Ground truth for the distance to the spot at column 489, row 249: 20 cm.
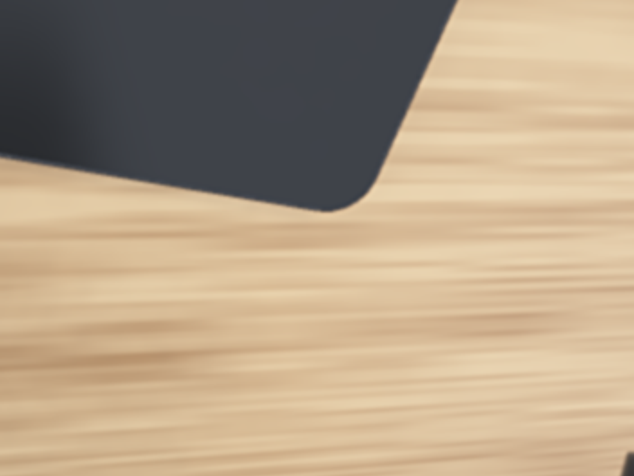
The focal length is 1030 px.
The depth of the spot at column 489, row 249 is 20 cm.
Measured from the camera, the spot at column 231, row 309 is 19 cm away.
